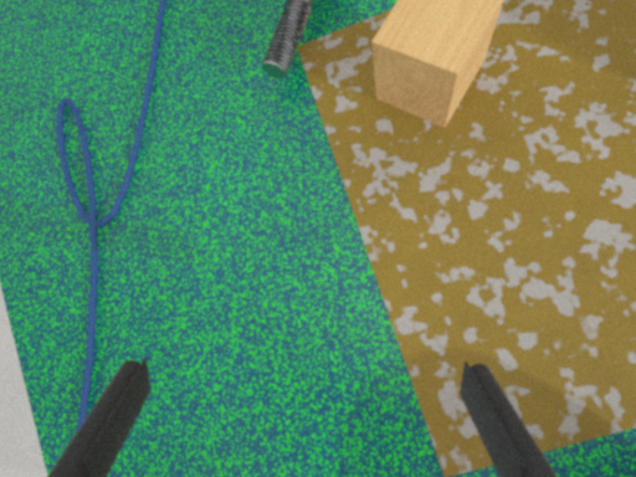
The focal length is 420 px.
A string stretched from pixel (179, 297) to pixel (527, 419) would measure 18.5 centimetres.
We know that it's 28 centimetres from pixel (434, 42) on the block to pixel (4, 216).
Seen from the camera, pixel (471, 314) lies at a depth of 20.3 centimetres.
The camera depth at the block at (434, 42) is 18.6 centimetres.
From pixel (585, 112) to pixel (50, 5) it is 37.1 centimetres.
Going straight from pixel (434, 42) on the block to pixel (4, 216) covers 28 centimetres.
